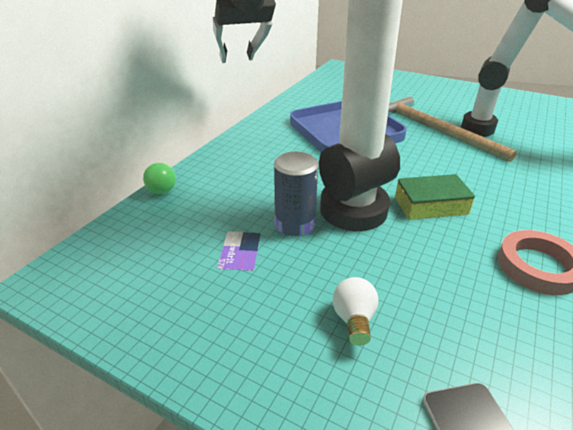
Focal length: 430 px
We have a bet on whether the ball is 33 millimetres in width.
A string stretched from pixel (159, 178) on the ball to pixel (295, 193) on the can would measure 260 millimetres.
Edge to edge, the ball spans 54 millimetres.
